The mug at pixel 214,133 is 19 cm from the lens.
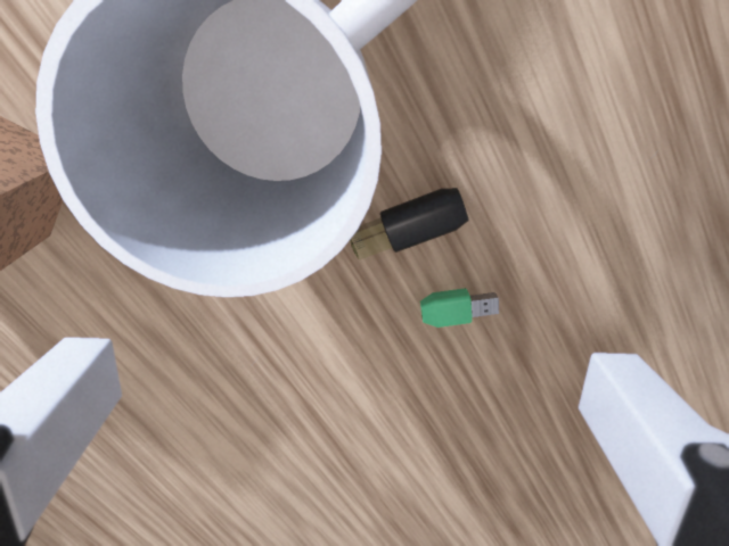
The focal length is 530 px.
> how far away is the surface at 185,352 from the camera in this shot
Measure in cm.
23.5 cm
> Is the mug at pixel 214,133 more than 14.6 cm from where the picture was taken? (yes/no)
Yes
